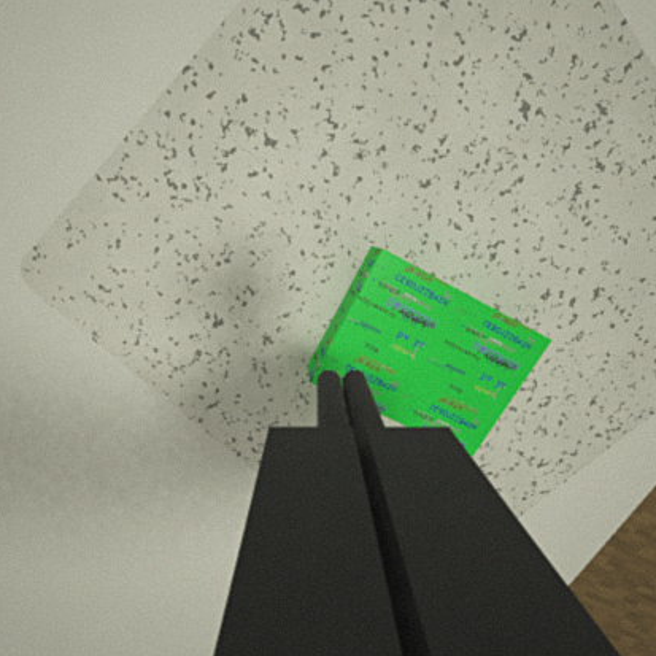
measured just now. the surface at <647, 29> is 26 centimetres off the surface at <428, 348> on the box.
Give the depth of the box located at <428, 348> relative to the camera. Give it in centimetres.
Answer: 26 centimetres.
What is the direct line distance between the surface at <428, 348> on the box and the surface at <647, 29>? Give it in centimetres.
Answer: It comes to 26 centimetres.
